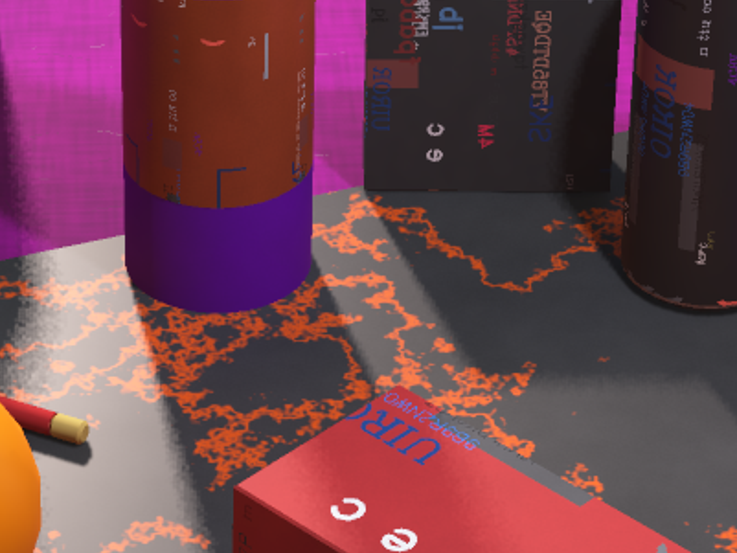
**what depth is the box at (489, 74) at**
around 129.2 centimetres

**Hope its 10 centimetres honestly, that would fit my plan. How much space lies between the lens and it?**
around 129.2 centimetres

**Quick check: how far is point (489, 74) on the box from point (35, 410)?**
around 19.6 centimetres

